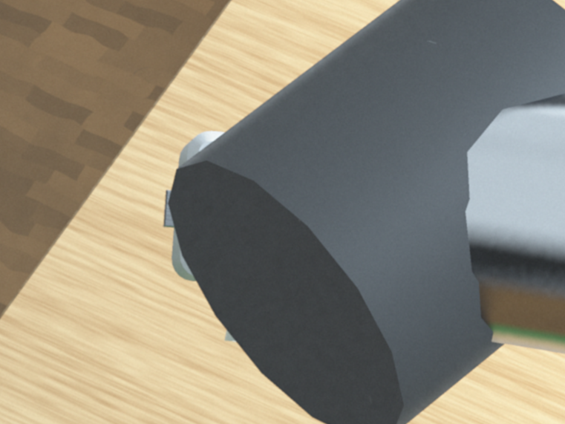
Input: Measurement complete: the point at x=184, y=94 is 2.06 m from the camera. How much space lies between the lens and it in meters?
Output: 2.06 m
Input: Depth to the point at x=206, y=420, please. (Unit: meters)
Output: 1.94 m
